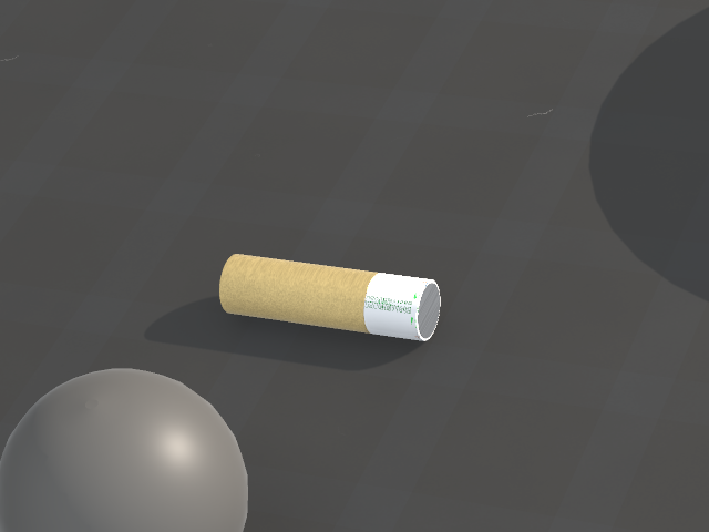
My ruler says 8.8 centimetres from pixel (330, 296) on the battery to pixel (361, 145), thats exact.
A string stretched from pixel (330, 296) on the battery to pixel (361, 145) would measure 8.8 centimetres.
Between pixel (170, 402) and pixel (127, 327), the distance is 11.7 centimetres.
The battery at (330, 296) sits 67.6 centimetres from the camera.
